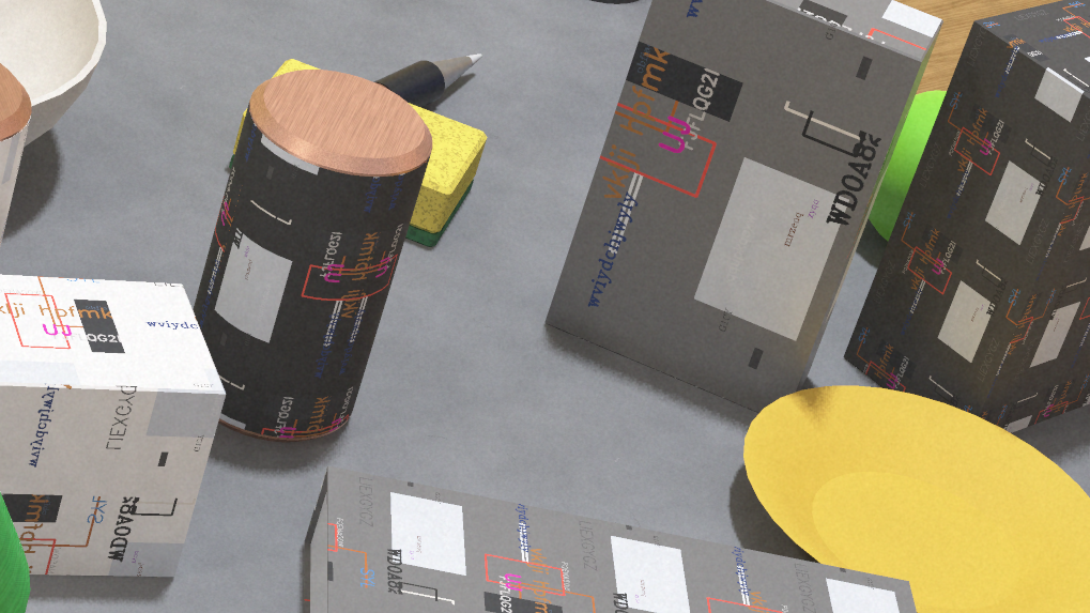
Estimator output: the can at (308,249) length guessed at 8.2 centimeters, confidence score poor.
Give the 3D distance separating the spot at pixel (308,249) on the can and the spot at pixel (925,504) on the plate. 27.6 centimeters
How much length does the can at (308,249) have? 13.4 centimeters
